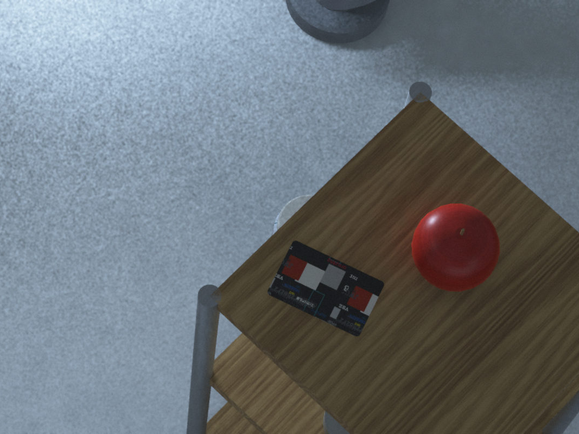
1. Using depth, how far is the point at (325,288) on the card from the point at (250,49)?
0.65 m
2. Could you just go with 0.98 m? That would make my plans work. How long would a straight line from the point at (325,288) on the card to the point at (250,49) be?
0.65 m
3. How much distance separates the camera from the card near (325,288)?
1.77 m
